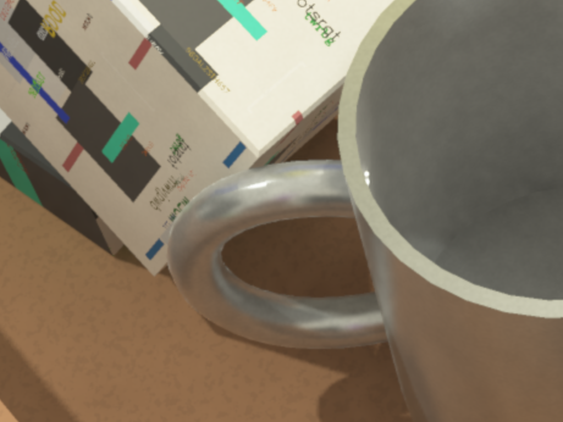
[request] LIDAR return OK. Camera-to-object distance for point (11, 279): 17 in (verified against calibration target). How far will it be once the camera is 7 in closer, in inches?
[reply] 10
